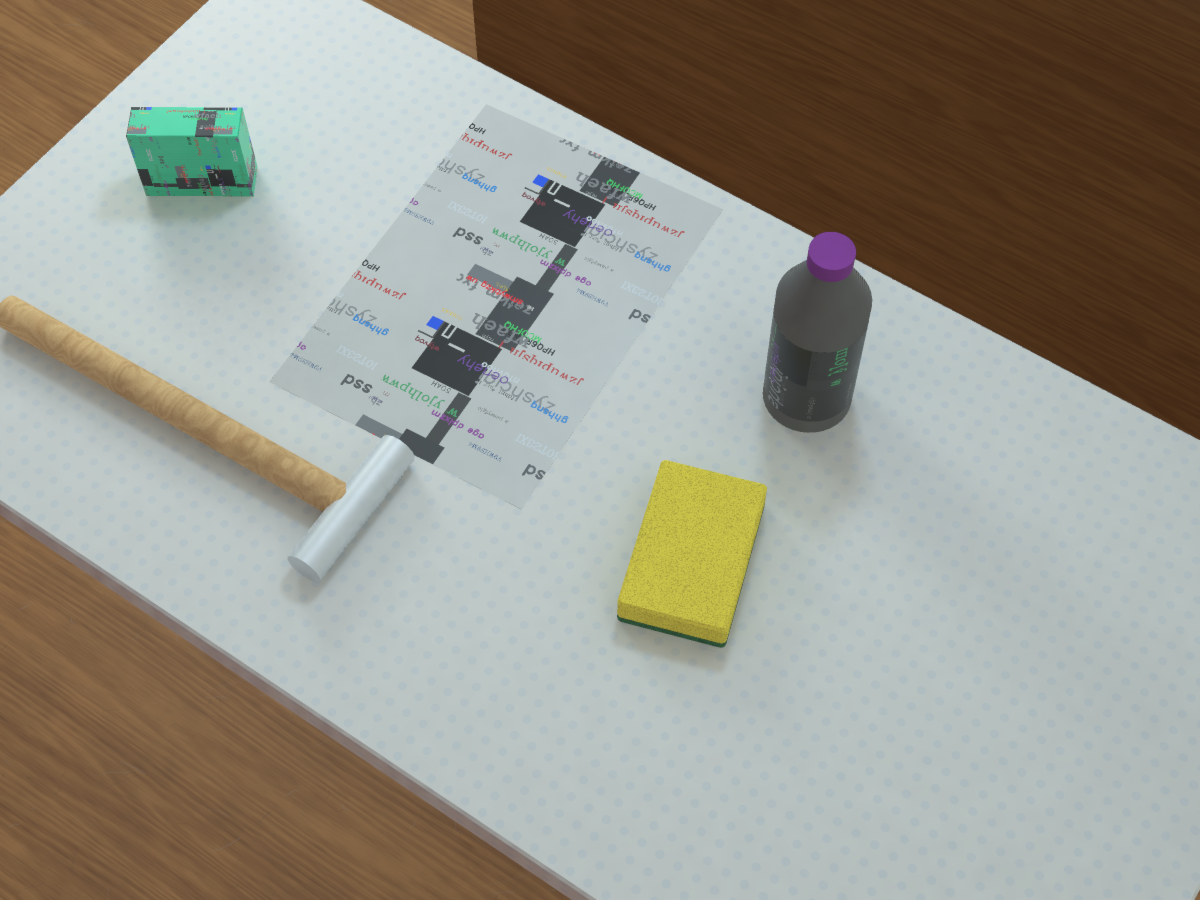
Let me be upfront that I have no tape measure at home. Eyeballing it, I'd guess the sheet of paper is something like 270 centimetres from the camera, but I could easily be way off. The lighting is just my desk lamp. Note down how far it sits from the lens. 137 centimetres
